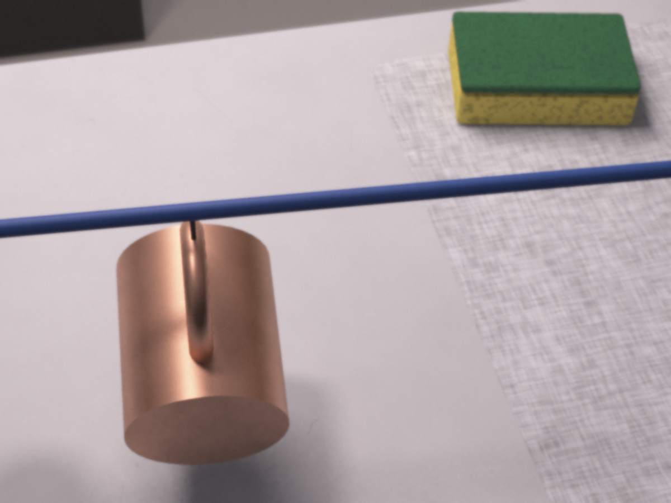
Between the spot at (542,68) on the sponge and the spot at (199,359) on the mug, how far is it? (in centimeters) I'd say 33.3 cm.
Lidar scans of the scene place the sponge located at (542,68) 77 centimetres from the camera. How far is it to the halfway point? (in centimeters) Going by the figure you gave, it's 38.5 cm.
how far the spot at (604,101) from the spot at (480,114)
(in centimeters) I get 7.3 cm.
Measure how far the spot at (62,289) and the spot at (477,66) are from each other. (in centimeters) I get 27.2 cm.
